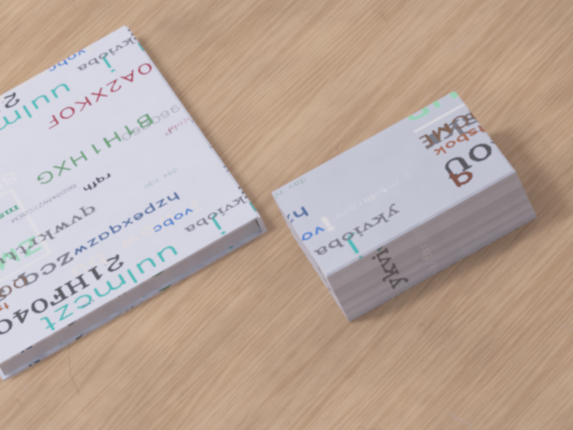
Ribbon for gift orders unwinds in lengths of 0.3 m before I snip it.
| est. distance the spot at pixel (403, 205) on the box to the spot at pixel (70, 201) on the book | 0.19 m |
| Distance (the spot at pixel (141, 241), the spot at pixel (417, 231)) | 0.15 m |
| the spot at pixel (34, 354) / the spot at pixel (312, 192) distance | 0.14 m |
